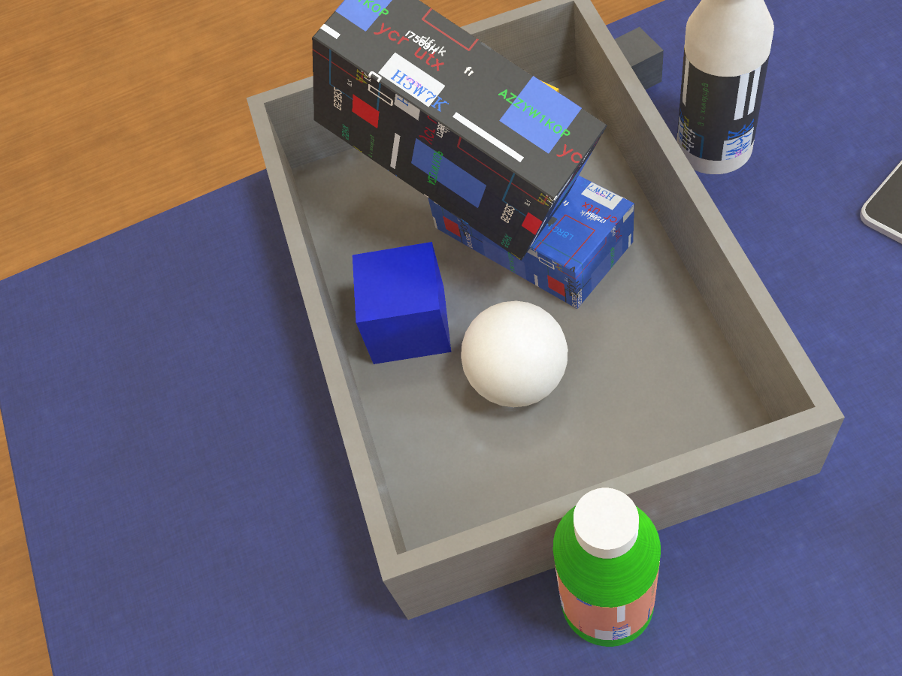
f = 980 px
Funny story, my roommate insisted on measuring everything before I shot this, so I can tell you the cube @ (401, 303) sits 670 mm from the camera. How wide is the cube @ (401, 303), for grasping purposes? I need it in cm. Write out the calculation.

Distance from the camera = 67.0 cm, as given
Edge pixels: (355, 310), (444, 296)
Span in the image = √((444 - 355)² + (310 - 296)²) = 90 px
Actual span = distance from the camera × span in the image / focal length = 67.0 × 90 / 980 = 6.2 cm
